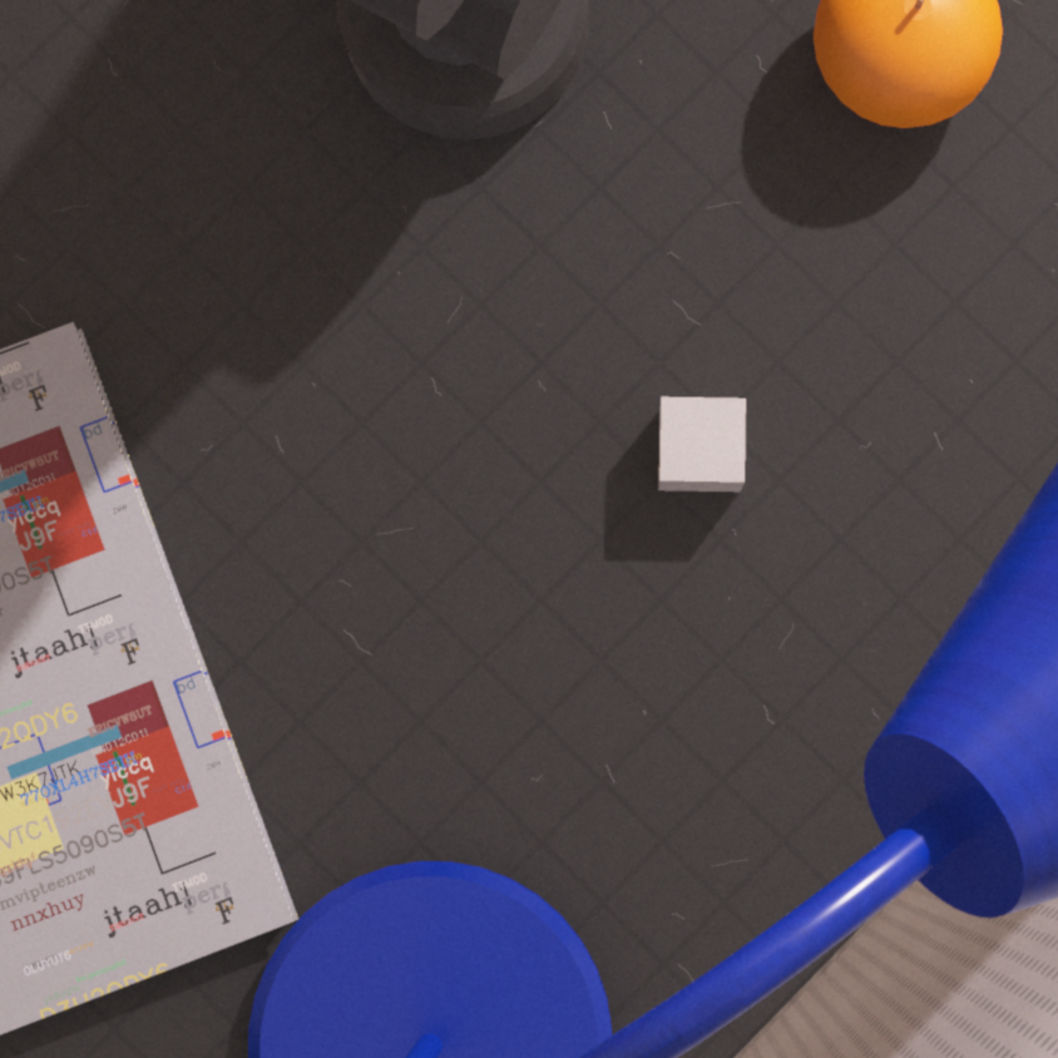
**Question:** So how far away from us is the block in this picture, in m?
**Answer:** About 0.882 metres from the camera.

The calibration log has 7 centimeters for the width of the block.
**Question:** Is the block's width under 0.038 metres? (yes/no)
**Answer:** no

